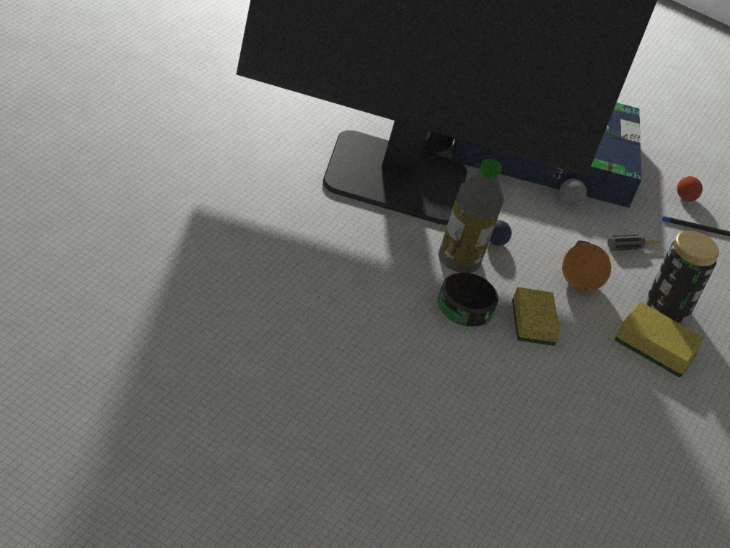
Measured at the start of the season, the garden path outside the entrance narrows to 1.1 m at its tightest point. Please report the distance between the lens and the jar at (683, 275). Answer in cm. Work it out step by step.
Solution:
True span ≈ 6.9 cm
Edges: (662, 263), (704, 285)
Apparent span = √((704 - 662)² + (285 - 263)²) = 47 px
Focal length ≈ 1420 px
Depth = focal length · true span / apparent span = 1420 · 6.9 / 47 = 208.5 cm
